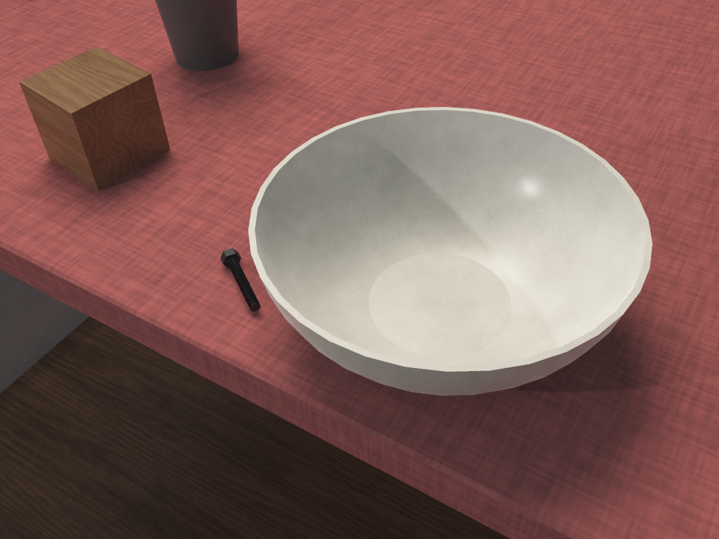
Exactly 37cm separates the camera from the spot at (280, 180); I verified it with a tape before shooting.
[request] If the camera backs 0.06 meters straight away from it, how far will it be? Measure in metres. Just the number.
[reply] 0.43
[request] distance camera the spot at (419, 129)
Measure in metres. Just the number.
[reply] 0.409
